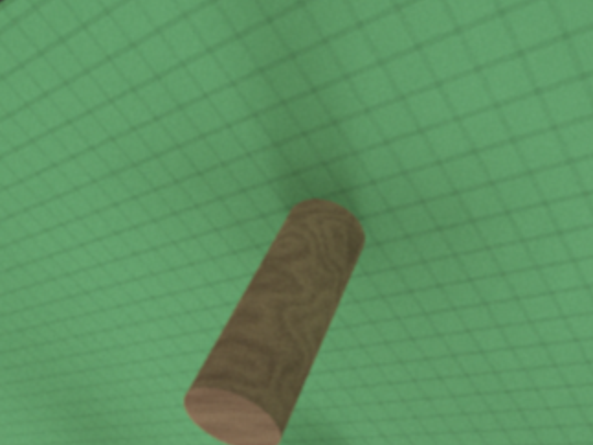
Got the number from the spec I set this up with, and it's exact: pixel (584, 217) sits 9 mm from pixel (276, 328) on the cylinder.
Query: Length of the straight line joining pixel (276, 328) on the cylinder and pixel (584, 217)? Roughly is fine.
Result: About 9 cm, going by the photo. Is 9 mm a typo?
